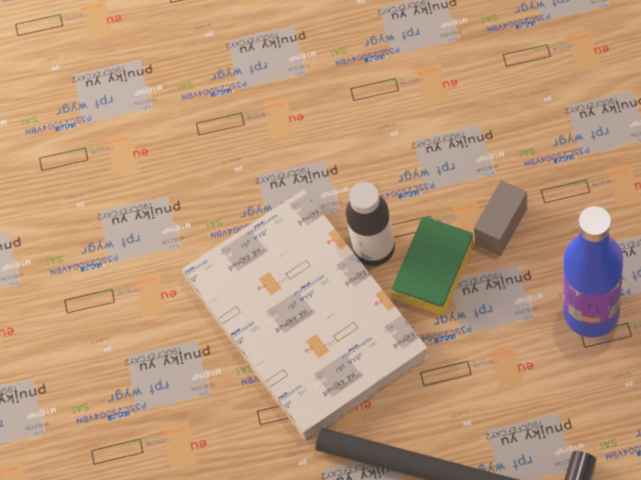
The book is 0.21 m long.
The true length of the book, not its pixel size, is 0.21 m.
